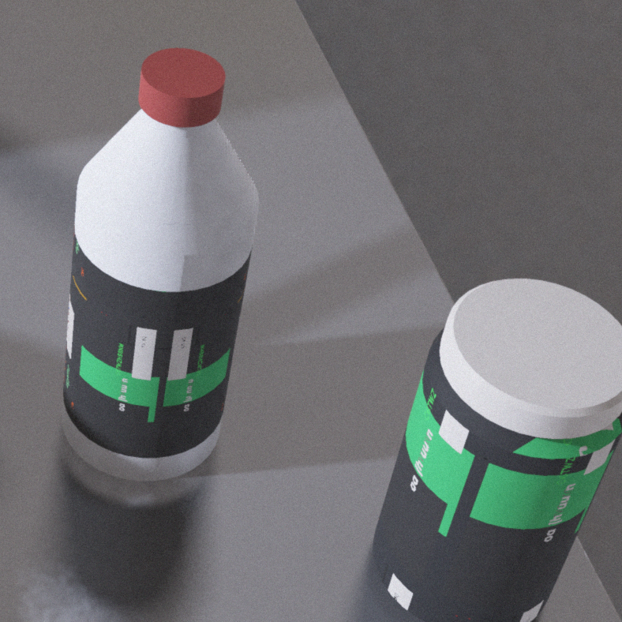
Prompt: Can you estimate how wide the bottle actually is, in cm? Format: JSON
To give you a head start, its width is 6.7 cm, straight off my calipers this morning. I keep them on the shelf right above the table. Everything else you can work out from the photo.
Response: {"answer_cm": 6.7}

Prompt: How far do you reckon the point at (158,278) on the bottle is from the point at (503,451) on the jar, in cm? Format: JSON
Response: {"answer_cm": 14}

